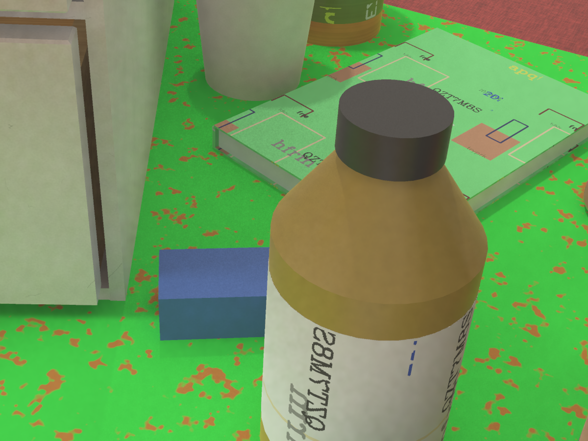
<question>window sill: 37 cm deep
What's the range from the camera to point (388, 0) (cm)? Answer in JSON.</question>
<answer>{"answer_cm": 265.4}</answer>
